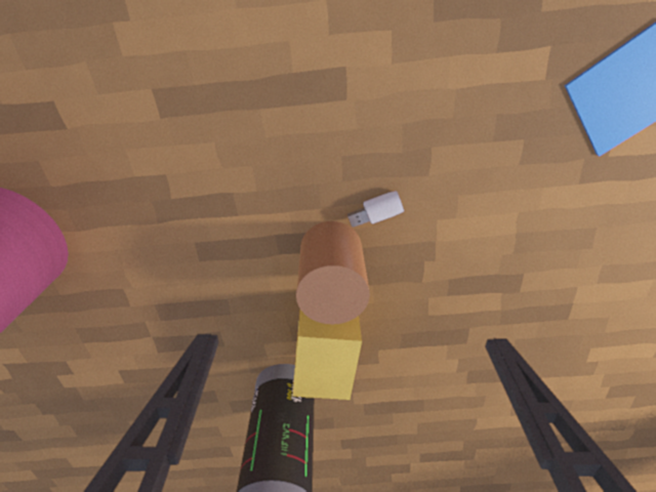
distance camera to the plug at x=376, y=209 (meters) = 0.24
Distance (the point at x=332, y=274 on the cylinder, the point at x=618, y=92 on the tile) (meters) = 0.187
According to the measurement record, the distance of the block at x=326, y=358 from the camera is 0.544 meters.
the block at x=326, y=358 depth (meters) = 0.544
